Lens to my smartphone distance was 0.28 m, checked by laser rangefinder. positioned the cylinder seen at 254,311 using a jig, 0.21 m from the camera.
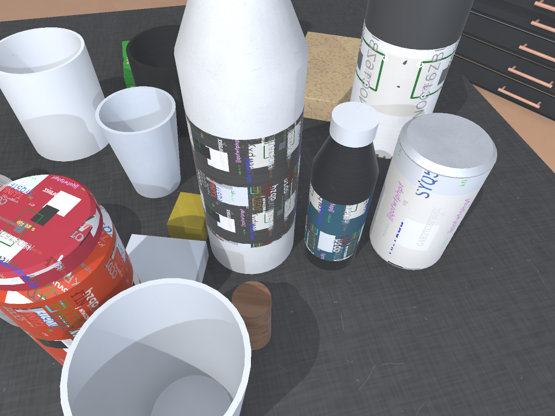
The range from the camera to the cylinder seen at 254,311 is 0.21 m.
